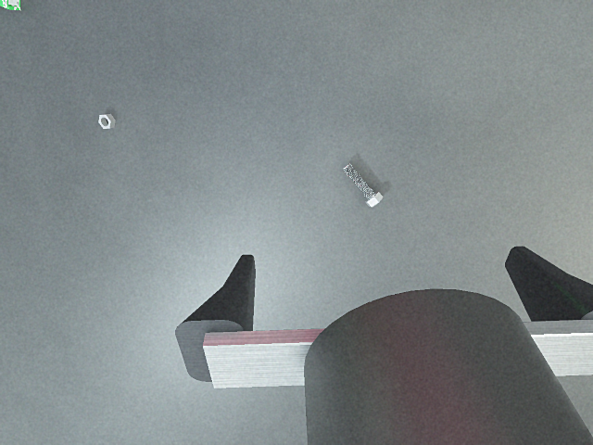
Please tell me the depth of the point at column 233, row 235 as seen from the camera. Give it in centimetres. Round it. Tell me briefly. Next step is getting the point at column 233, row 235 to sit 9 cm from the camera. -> Around 29 cm.
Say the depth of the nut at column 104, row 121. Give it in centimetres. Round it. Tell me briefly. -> Somewhere near 28 cm.
